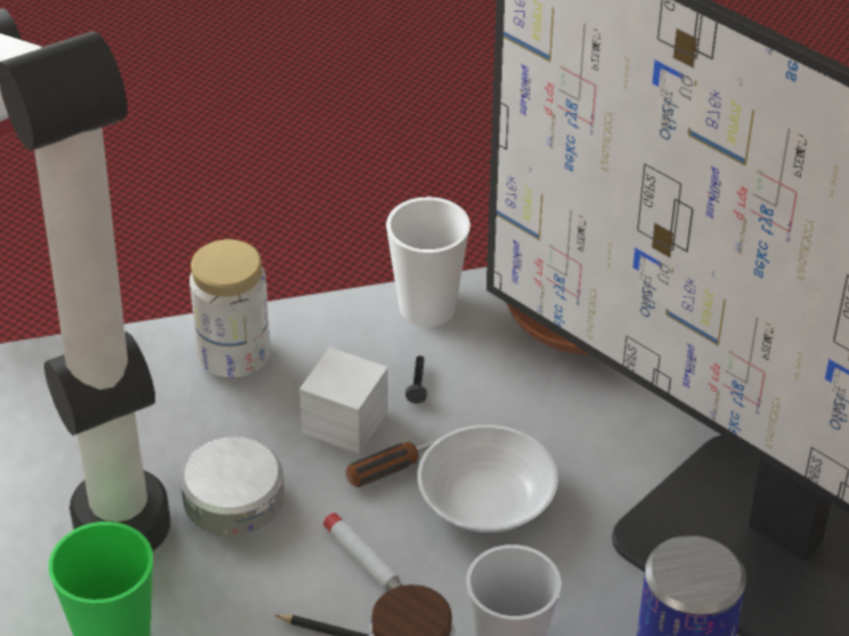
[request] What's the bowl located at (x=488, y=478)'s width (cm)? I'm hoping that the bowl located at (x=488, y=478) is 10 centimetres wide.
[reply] 12
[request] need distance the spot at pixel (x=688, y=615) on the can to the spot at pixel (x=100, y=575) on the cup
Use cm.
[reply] 45
